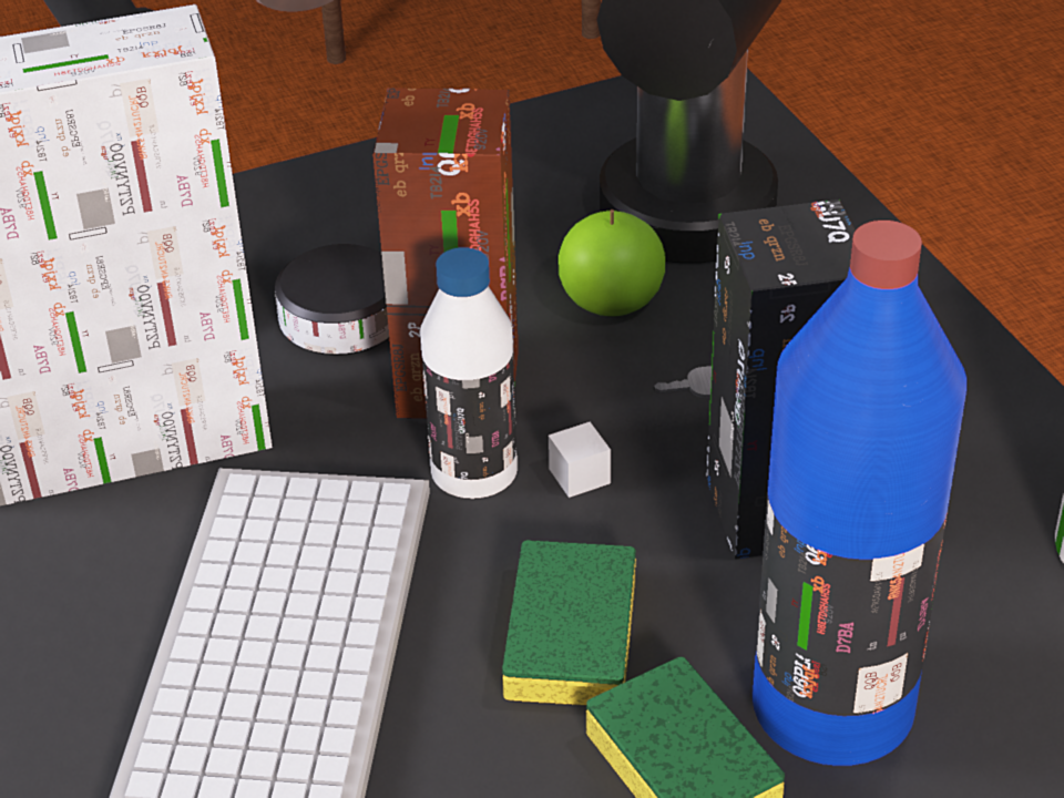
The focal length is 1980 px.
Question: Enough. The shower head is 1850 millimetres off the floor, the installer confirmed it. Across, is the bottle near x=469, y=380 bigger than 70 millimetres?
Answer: No

